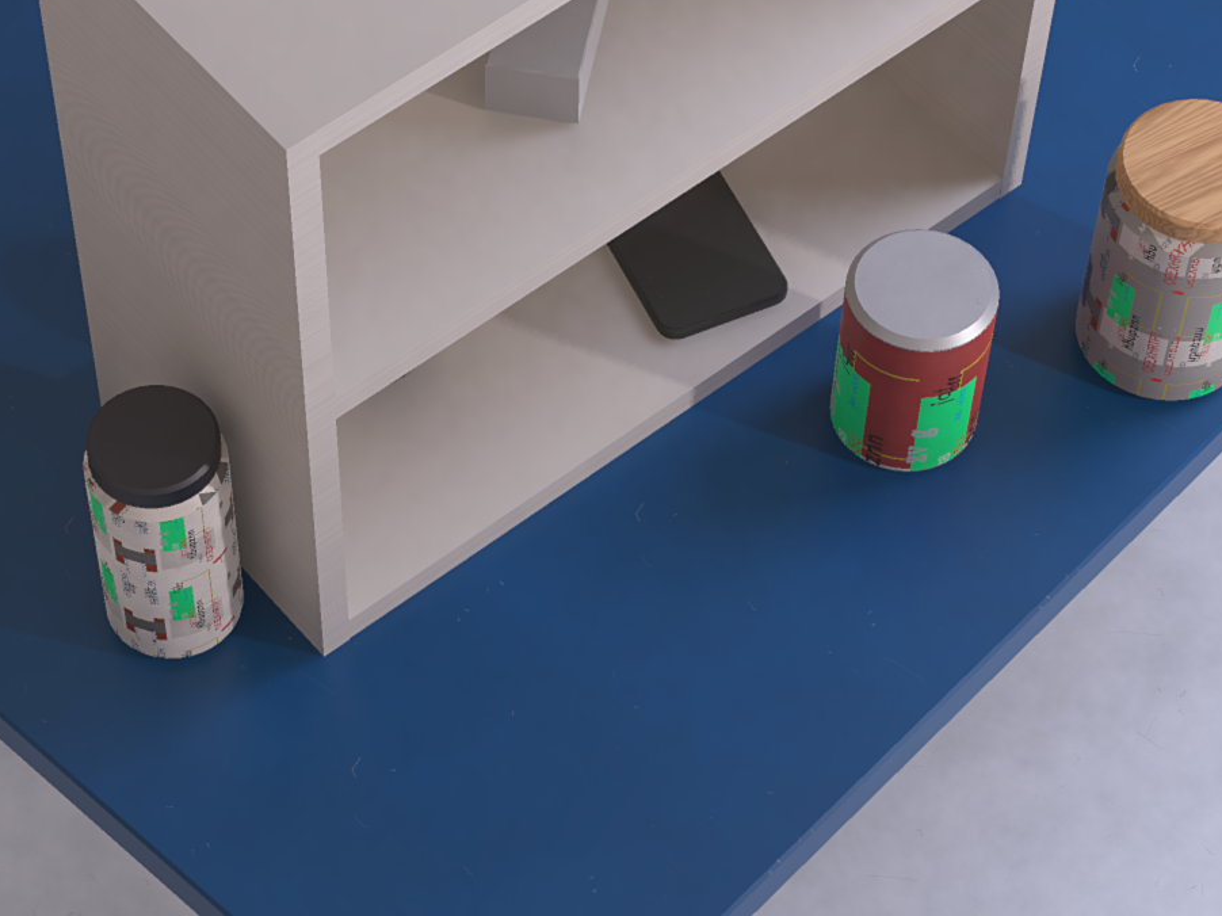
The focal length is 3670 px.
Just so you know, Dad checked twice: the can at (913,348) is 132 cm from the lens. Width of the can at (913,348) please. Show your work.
Depth = 132.0 cm (your figure)
Edge pixels: (839, 341), (987, 359)
Span in pixels = √((987 − 839)² + (359 − 341)²) = 149 px
Physical span = depth × span in pixels ÷ focal length = 132.0 × 149 ÷ 3670 = 5.4 cm
